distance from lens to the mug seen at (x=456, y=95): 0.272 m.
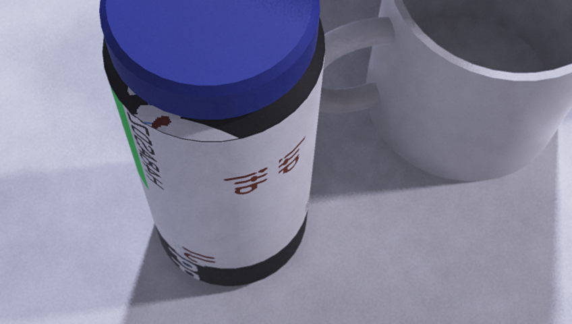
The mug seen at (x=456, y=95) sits 0.272 m from the camera.
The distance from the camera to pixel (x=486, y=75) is 0.257 m.
